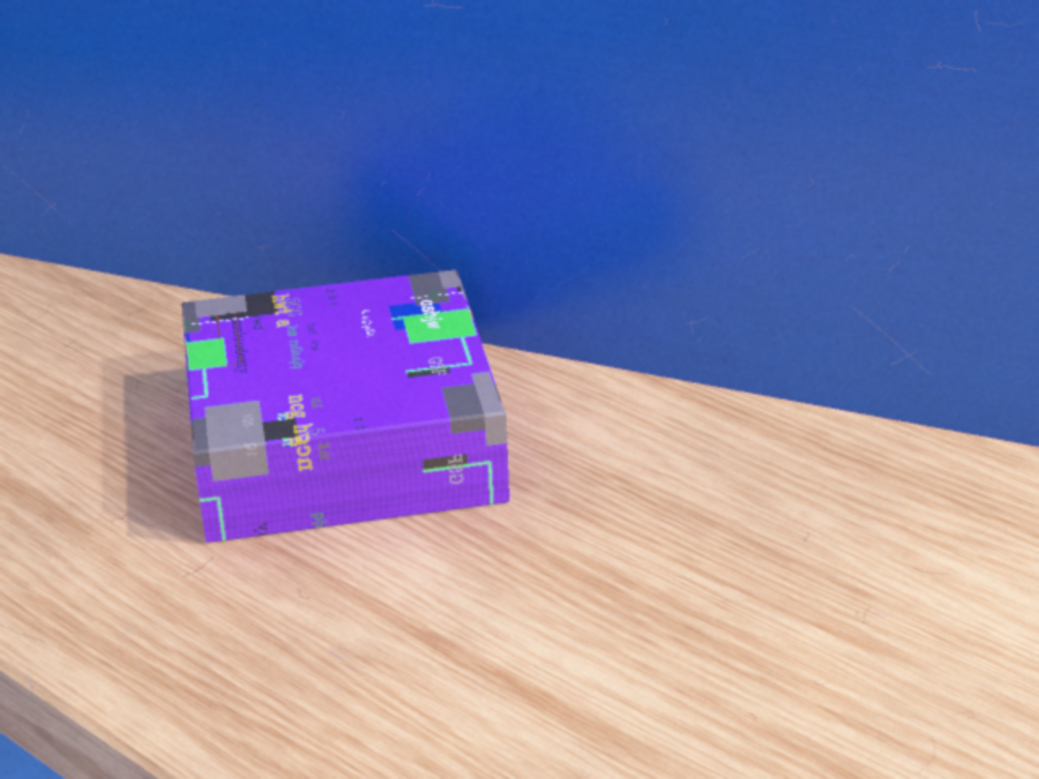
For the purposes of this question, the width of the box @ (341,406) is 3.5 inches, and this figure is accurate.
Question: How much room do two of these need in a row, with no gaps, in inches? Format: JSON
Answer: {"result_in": 7}

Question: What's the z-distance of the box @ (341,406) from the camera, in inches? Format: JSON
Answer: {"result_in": 22}

